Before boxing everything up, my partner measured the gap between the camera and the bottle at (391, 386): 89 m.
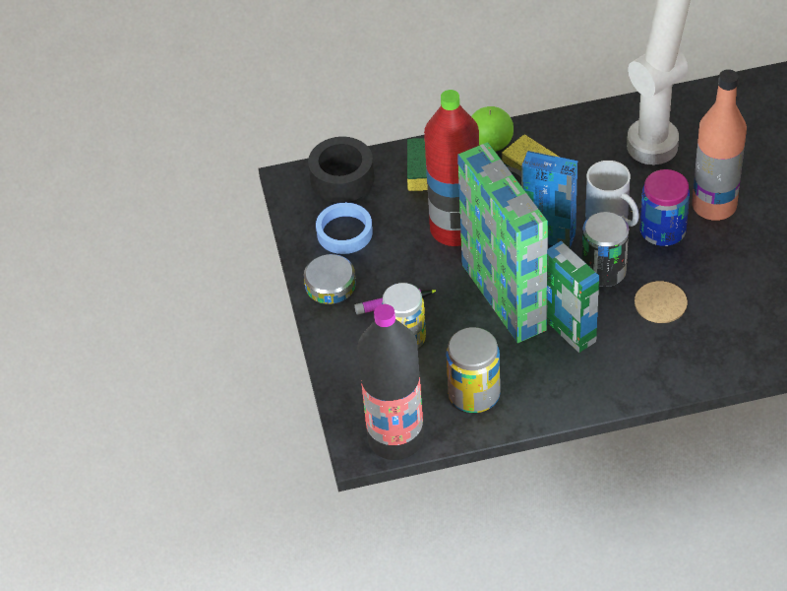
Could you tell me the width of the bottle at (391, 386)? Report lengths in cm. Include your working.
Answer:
89 m can't be right, so I'll go by the picture.
Depth ≈ 287.7 cm
Edges: (362, 385), (419, 379)
Apparent size = √((419 − 362)² + (385 − 379)²) = 57 px
Focal length ≈ 1940 px
Actual size = depth × apparent size / focal length = 287.7 × 57 / 1940 = 8.5 cm
